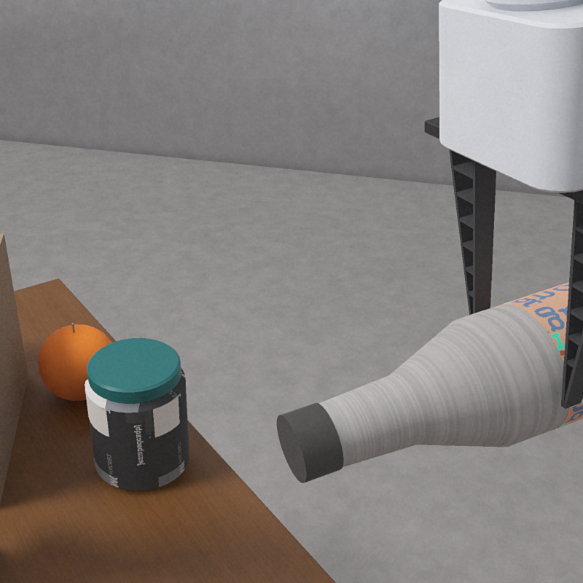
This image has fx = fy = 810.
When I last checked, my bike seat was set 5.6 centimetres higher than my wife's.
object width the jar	8.3 centimetres
